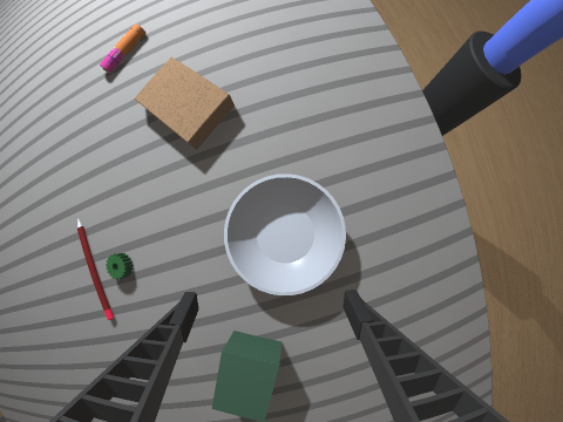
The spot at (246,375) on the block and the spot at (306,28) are 362 millimeters apart.
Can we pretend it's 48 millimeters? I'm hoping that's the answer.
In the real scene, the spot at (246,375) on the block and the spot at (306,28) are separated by 362 millimeters, point to point.
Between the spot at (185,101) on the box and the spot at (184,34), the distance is 118 millimeters.
